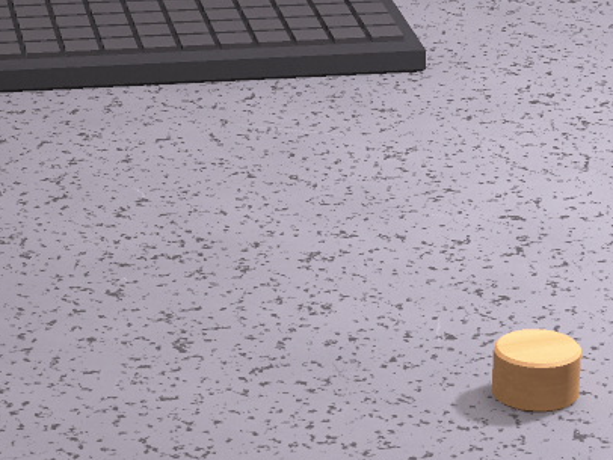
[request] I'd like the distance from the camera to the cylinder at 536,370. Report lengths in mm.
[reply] About 1049 millimeters.
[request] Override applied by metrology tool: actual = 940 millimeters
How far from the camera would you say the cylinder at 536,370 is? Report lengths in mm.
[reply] 940 millimeters.
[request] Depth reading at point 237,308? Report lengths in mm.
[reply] About 1024 millimeters.
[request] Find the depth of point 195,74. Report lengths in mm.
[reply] About 1244 millimeters.
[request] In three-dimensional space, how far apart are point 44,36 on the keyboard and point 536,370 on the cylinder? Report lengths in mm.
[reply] About 393 millimeters.
